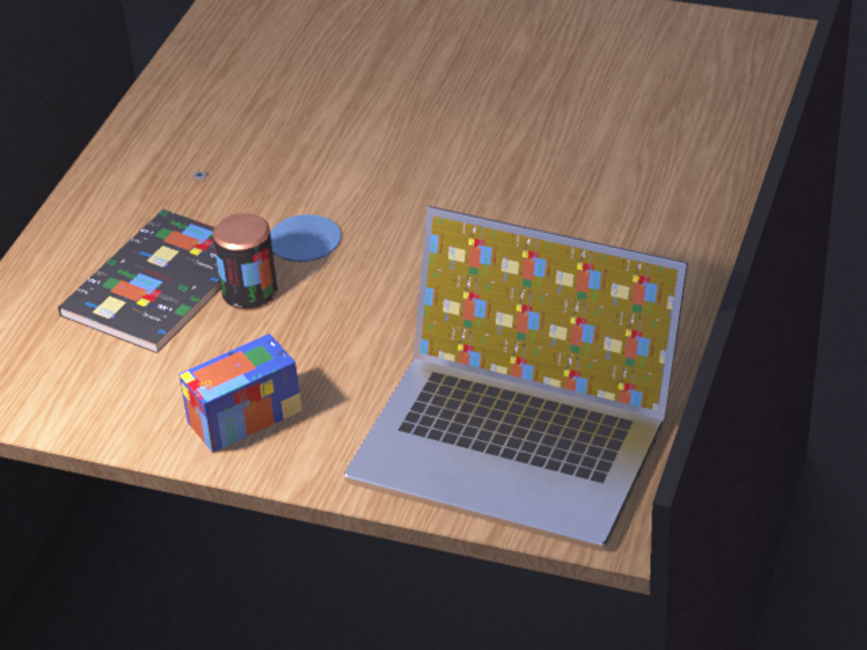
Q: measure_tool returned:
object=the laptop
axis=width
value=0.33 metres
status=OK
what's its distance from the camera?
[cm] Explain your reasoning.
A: Real size ≈ 33.0 cm, as given
Edge pixels: (415, 344), (666, 412)
Size in the image = √((666 - 415)² + (412 - 344)²) = 260 px
Focal length ≈ 2070 px
Depth = focal length · real size / size in the image = 2070 · 33.0 / 260 = 262.7 cm
